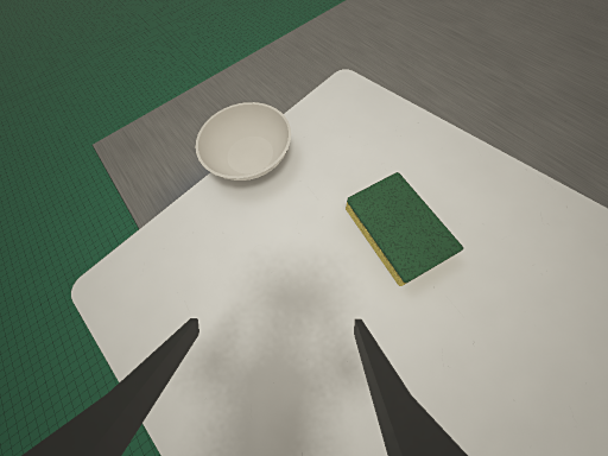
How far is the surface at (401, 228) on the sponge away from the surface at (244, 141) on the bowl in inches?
about 9 in
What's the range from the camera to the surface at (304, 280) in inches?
about 10 in
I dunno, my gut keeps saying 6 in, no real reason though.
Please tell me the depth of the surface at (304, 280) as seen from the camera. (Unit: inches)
about 10 in
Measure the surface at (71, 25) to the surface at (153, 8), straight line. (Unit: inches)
about 23 in
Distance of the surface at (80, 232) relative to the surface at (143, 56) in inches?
about 45 in
